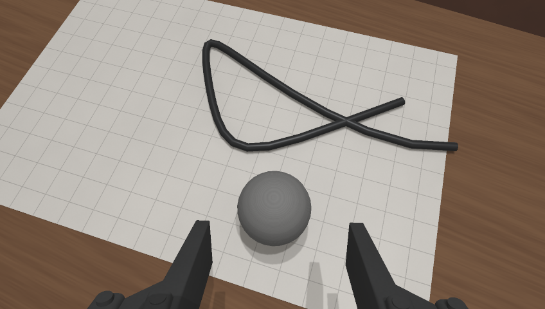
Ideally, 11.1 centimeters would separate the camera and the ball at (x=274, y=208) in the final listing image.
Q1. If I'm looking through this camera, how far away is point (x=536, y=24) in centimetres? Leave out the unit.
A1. 55.2

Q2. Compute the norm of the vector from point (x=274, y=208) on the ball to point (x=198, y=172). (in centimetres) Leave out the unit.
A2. 7.6

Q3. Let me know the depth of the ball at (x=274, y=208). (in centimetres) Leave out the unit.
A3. 17.3

